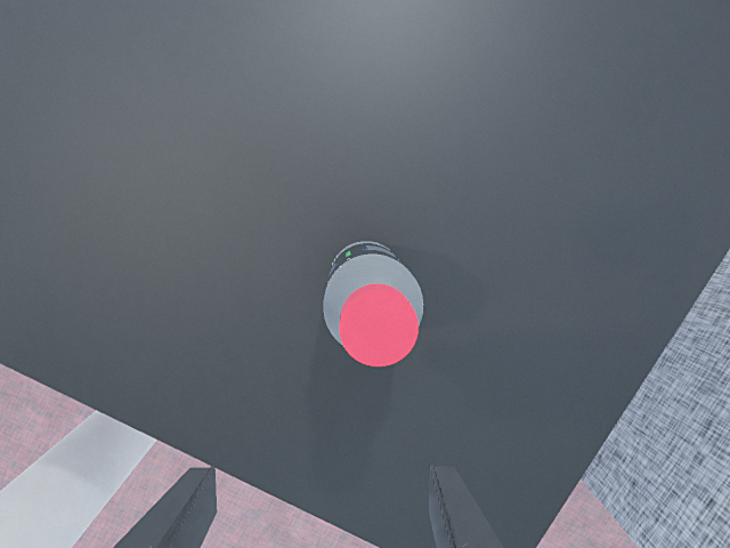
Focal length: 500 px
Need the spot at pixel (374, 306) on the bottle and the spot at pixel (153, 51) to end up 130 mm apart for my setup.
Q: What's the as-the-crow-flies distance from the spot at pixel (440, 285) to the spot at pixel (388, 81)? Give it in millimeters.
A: Close to 128 mm.
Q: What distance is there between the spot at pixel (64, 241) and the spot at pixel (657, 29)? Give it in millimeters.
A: Close to 378 mm.
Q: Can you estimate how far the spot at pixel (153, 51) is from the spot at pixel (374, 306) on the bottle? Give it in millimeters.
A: I'd say 215 mm.
